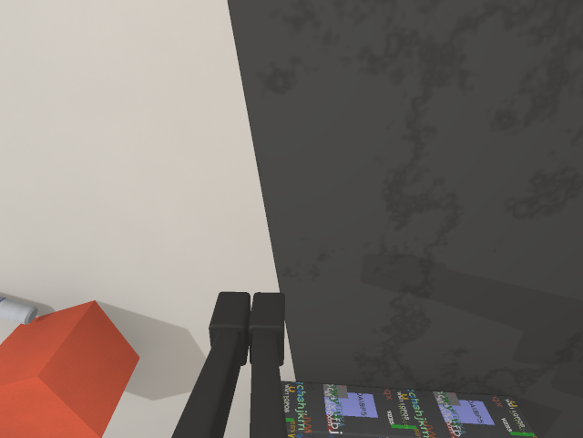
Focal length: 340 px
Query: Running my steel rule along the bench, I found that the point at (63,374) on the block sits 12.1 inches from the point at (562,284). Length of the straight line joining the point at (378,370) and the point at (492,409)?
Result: I get 3.6 inches.
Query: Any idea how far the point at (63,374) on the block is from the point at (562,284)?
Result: From what you told me, 12.1 inches.
